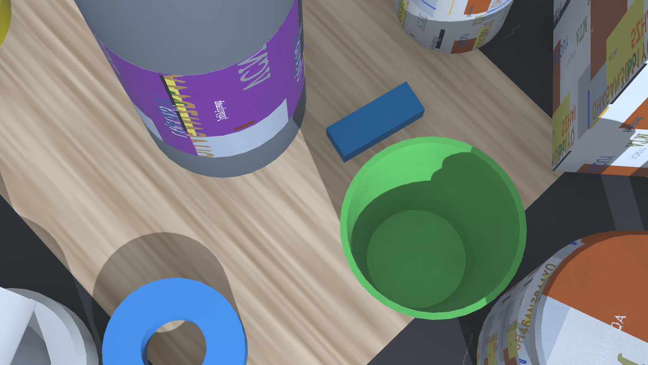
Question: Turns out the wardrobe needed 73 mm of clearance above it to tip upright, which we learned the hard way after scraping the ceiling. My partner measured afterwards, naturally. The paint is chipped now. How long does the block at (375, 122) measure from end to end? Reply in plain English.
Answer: Estimated 51 mm.

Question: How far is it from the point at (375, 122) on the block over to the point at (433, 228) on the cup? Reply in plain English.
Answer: I get 63 mm.

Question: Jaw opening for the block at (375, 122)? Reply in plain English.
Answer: 20 mm or so.

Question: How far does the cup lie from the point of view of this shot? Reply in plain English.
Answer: Close to 521 mm.

